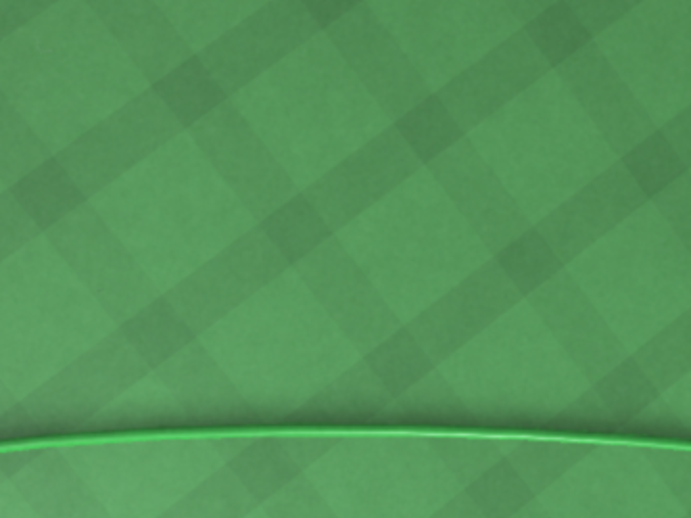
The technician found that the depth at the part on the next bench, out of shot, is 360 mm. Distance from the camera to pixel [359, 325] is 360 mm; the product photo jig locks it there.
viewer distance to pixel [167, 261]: 358 mm
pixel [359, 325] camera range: 360 mm
